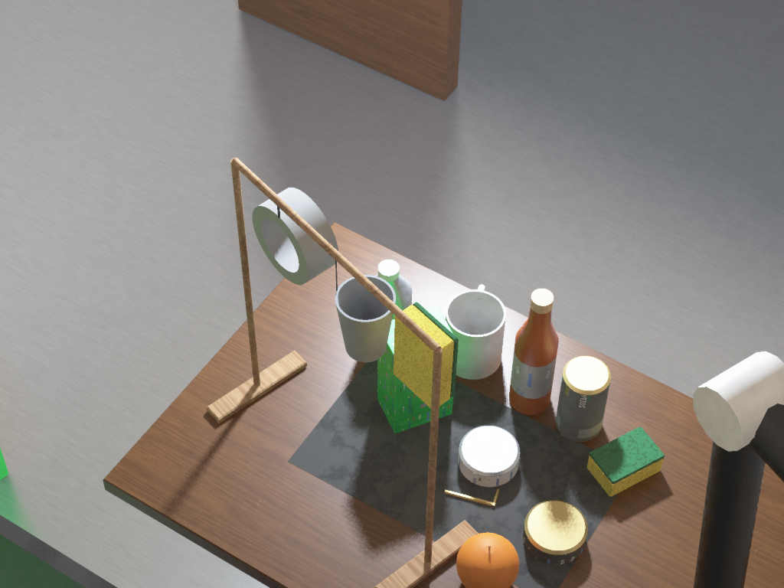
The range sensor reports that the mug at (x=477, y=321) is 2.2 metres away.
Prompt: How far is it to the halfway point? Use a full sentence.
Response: Going by the figure you gave, it's 1.1 metres.

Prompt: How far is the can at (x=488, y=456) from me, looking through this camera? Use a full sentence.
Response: The scene depth at the can at (x=488, y=456) is 2.1 metres.

